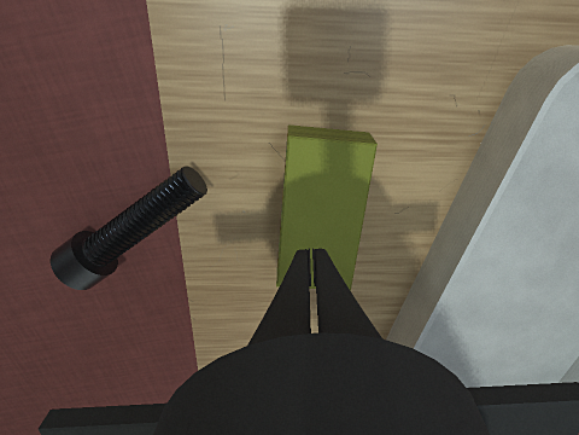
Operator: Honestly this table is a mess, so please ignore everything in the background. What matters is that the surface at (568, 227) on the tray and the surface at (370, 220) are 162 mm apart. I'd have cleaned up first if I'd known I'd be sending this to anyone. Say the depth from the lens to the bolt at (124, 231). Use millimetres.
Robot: Roughly 273 mm.
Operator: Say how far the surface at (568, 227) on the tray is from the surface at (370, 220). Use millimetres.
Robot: 162 mm.
